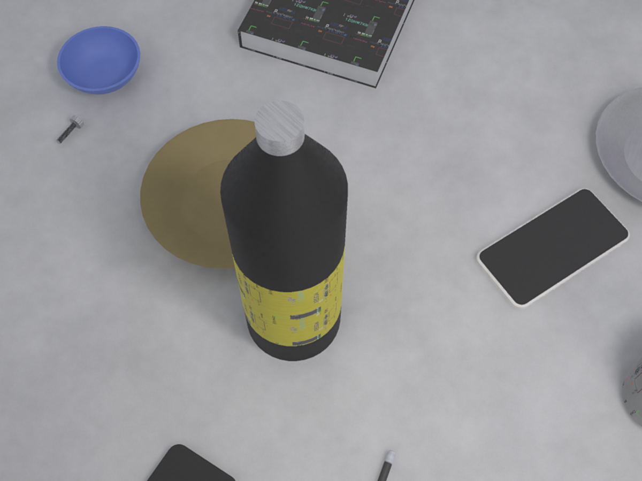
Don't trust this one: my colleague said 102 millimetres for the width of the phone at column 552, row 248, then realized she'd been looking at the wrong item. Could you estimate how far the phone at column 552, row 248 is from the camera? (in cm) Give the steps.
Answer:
Real size ≈ 7.0 cm
Endpoints: (533, 217), (572, 277)
Size in the image = √((572 - 533)² + (277 - 217)²) = 72 px
Focal length ≈ 820 px
Distance from the camera = focal length × real size / size in the image = 820 × 7.0 / 72 = 79.7 cm
